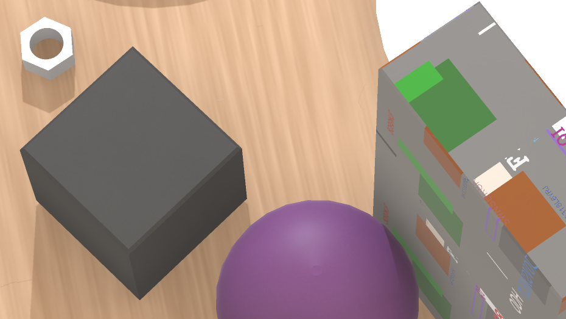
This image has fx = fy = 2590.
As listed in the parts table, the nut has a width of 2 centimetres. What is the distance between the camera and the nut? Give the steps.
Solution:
Physical span = 2.0 cm (your figure)
Opposite edges: (21, 50), (73, 47)
Span in pixels = sqrt((73 - 21)^2 + (50 - 47)^2) = 52 px
Depth = focal length * physical span / span in pixels = 2590 * 2.0 / 52 = 99.6 cm
